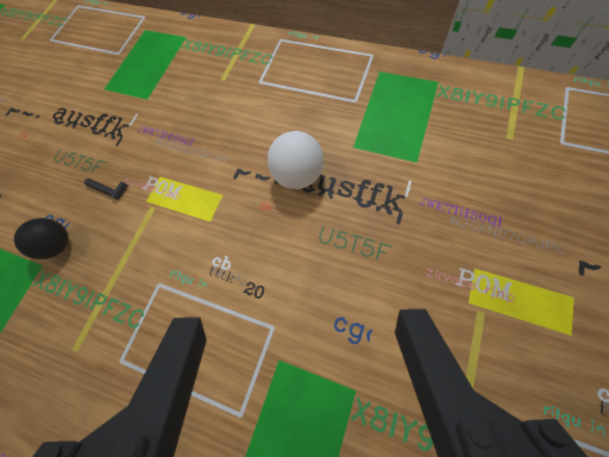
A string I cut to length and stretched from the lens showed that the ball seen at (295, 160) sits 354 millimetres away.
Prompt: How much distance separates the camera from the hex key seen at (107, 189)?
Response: About 434 millimetres

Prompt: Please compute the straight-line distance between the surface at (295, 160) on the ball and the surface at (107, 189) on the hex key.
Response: About 282 millimetres

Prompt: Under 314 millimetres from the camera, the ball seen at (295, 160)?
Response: Nope

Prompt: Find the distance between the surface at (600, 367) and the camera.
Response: About 310 millimetres

